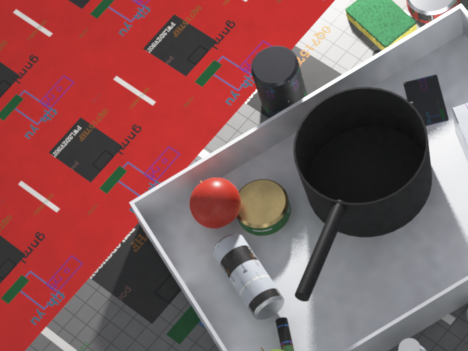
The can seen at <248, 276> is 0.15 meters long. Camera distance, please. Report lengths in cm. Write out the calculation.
Actual size ≈ 15.0 cm, as given
Edges: (222, 238), (273, 314)
Size in the image = √((273 − 222)² + (314 − 238)²) = 92 px
Focal length ≈ 1780 px
Distance from the camera = focal length × actual size / size in the image = 1780 × 15.0 / 92 = 290.2 cm
